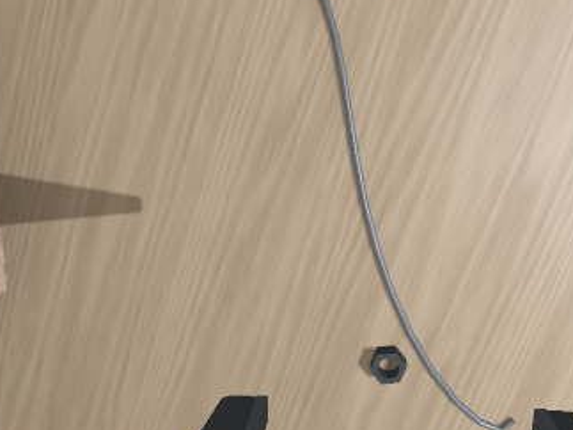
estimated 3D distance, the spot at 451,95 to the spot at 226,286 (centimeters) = 14.4
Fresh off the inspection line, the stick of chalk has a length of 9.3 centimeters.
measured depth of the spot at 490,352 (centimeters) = 26.8
